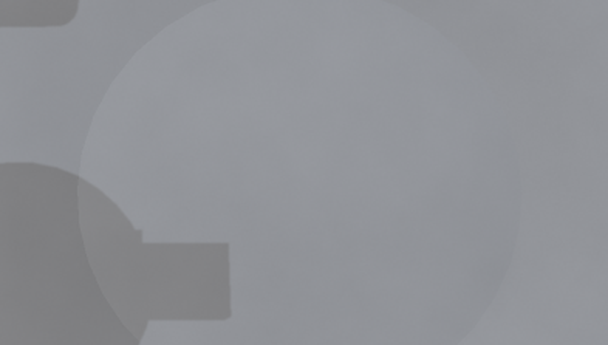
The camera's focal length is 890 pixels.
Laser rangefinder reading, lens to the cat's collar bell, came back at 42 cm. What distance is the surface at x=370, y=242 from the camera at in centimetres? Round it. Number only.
28
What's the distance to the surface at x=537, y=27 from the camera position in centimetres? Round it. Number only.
26
